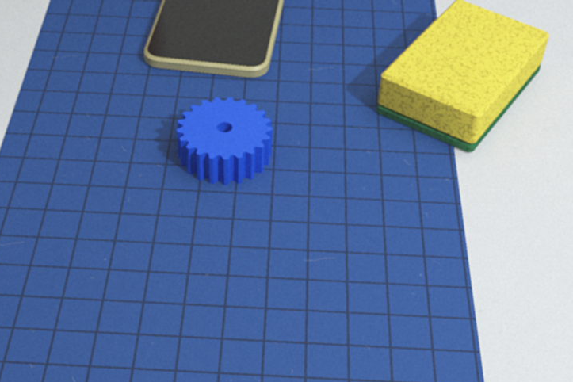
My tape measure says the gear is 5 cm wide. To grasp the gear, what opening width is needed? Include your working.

Physical span = 5.0 cm (as stated)
No estimate is needed, so the answer is 5.0 cm.
